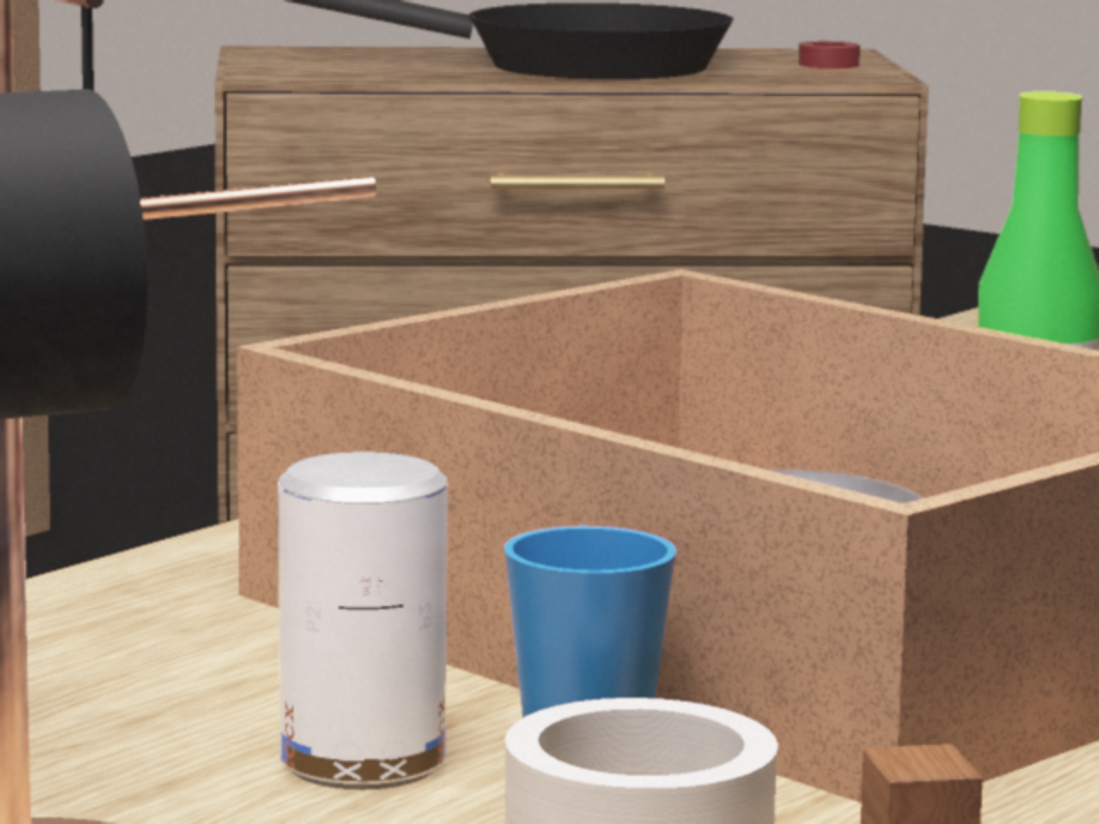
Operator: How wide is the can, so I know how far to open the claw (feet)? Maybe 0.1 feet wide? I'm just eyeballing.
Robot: Measured across, the can comes to 0.2 feet.
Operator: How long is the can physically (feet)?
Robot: The longest visible dimension of the can is 0.4 feet.
